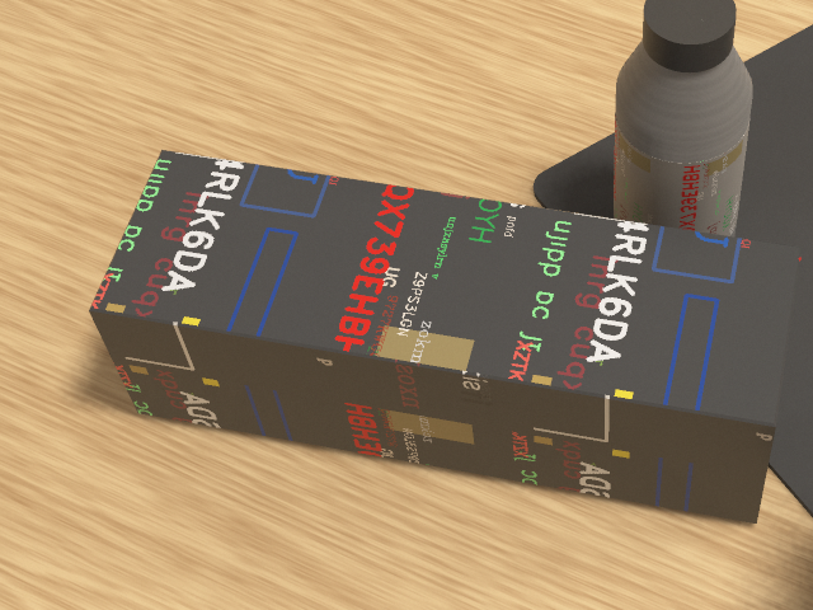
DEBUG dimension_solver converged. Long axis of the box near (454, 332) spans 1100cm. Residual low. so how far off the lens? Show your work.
1100cm can't be right, so I'll go by the picture.
Physical size ~ 22.4 cm
Opposite edges: (102, 282), (782, 385)
Size in the image = sqrt((782 - 102)**2 + (385 - 282)**2) = 688 px
Focal length ~ 1540 px
Depth = focal length * physical size / size in the image = 1540 * 22.4 / 688 = 50.1 cm
